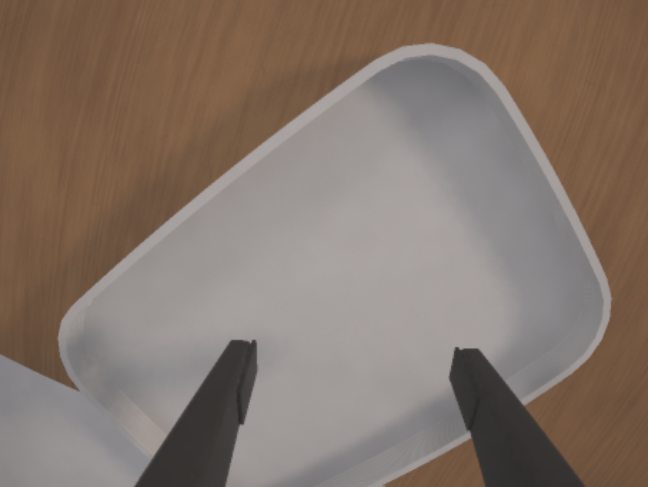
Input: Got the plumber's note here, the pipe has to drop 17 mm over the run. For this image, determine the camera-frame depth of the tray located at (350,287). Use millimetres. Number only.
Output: 171
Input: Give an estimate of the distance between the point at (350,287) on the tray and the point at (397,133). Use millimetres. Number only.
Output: 58
